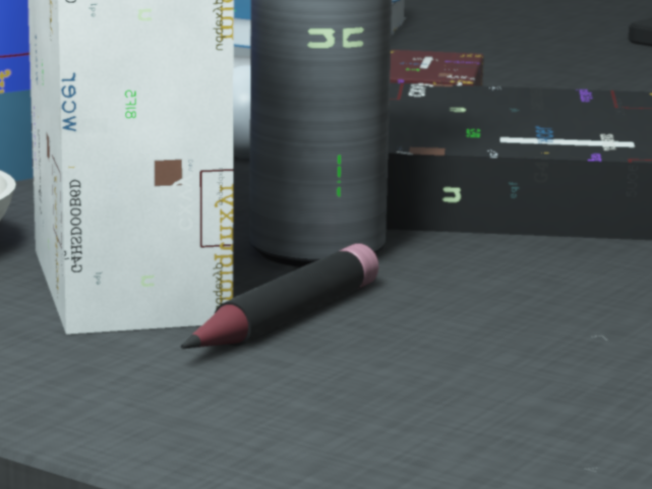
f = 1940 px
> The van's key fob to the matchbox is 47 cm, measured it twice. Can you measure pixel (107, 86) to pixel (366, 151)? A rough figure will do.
Approximately 13 cm.
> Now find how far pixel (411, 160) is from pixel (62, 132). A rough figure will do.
Approximately 19 cm.
